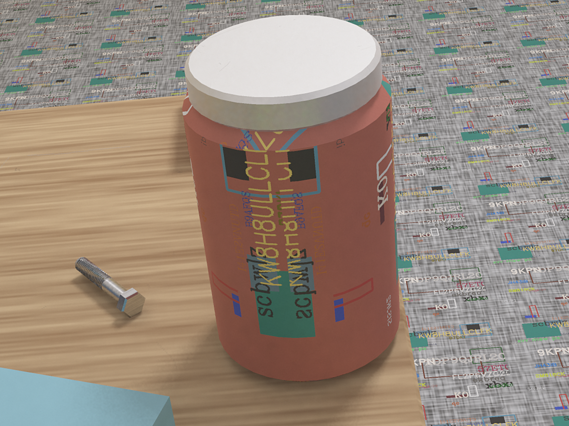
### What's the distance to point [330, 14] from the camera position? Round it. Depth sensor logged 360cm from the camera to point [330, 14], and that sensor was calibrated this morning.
360cm.

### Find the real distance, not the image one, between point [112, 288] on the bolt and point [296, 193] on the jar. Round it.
Roughly 18cm.

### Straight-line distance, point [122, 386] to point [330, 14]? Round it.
Roughly 314cm.

